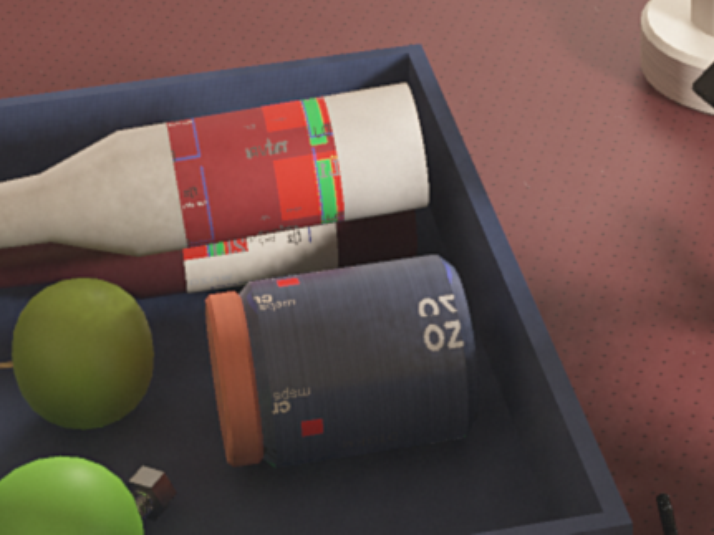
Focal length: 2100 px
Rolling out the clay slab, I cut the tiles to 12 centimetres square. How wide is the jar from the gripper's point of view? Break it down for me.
Distance ≈ 89.2 cm
Endpoints: (214, 382), (474, 343)
Span in pixels = sqrt((474 - 214)^2 + (382 - 343)^2) = 263 px
Physical span = distance * span in pixels / focal length = 89.2 * 263 / 2100 = 11.2 cm
